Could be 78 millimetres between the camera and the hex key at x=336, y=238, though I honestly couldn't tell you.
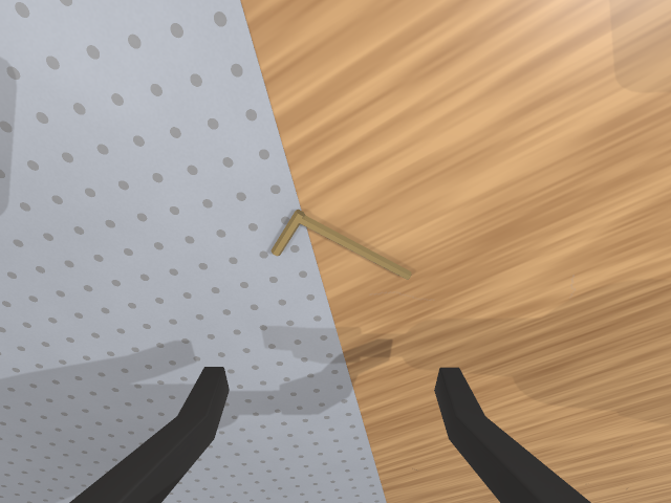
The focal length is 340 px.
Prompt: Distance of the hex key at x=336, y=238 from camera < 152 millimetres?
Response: Yep.

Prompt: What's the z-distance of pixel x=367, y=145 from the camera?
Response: Around 89 millimetres.

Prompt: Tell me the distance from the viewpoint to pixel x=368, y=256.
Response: Estimated at 104 millimetres.

